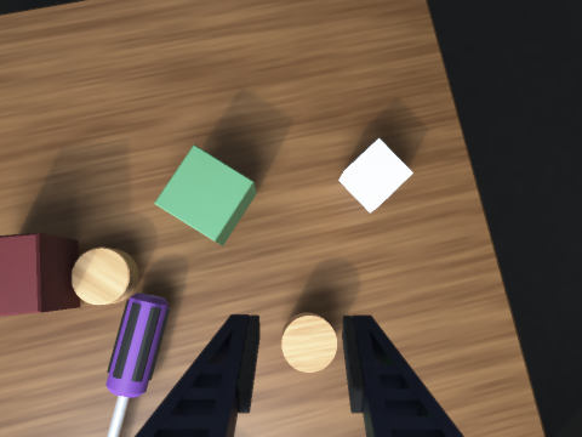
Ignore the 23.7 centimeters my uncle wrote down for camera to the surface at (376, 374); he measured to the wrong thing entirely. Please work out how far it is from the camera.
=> 9.8 centimeters
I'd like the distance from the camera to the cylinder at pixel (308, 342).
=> 28.3 centimeters
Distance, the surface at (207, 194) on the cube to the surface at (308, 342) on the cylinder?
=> 10.3 centimeters
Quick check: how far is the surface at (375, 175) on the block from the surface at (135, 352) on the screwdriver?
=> 17.5 centimeters
